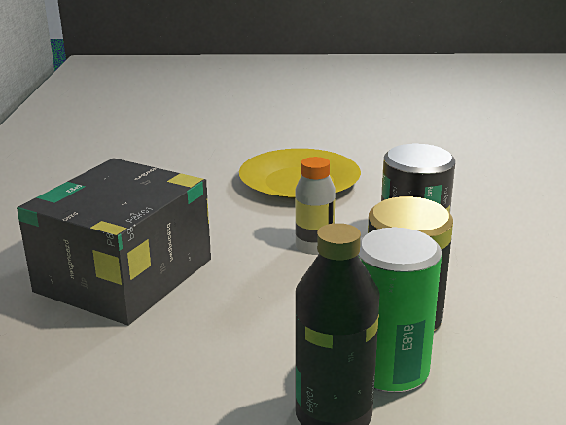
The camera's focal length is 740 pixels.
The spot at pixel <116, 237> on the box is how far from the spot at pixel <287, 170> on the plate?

About 391 millimeters.

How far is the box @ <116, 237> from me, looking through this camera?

647 millimeters or so.

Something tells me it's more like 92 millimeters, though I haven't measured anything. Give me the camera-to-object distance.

The box @ <116, 237> sits about 647 millimeters away.

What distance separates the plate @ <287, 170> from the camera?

Estimated at 998 millimeters.

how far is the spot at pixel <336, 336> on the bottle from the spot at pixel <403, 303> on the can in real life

It comes to 71 millimeters.

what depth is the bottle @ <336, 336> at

I'd estimate 516 millimeters.

